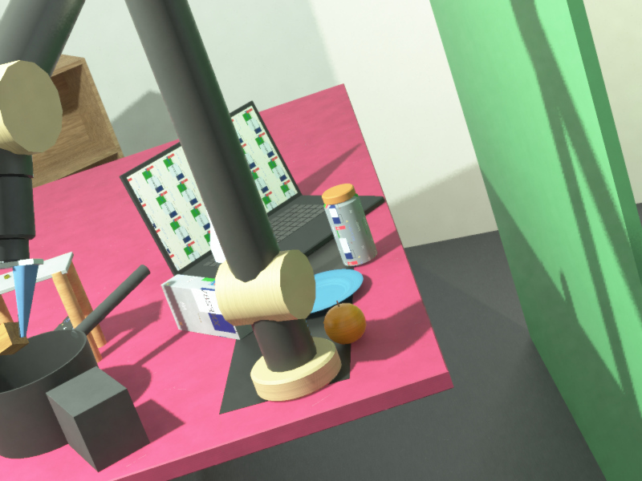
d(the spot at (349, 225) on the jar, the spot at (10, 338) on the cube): 0.92m
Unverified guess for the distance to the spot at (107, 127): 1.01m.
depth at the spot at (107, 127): 3.83m
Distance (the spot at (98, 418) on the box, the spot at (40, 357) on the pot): 0.32m
